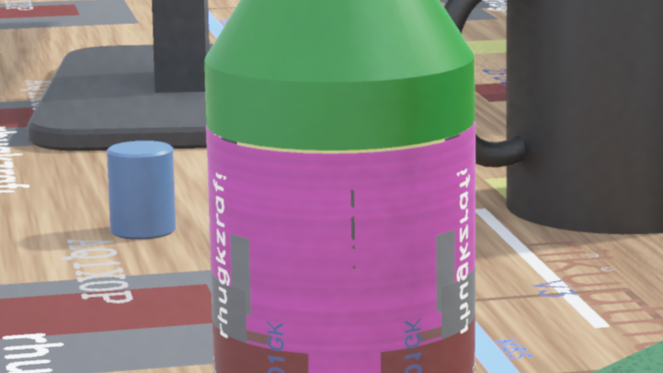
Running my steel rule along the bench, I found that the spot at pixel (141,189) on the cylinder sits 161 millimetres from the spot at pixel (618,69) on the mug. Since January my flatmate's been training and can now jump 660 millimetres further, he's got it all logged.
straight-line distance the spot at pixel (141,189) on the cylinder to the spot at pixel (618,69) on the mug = 161 millimetres
